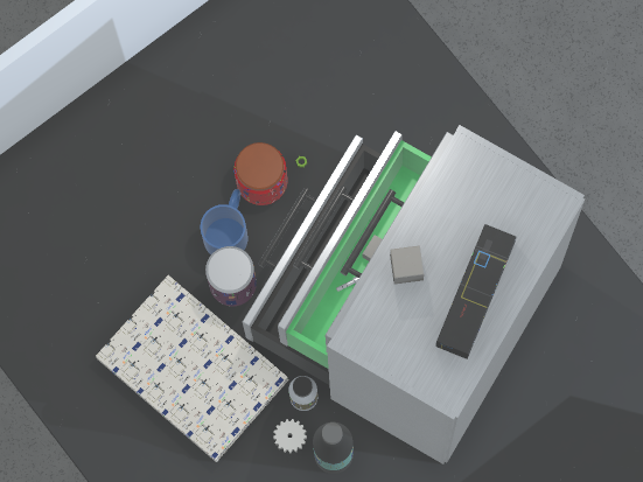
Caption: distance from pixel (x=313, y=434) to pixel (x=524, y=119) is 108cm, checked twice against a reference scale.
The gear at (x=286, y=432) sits 400cm from the camera.
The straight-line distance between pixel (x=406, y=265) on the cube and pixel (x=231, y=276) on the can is 48cm.
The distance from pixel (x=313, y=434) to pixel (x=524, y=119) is 108cm.
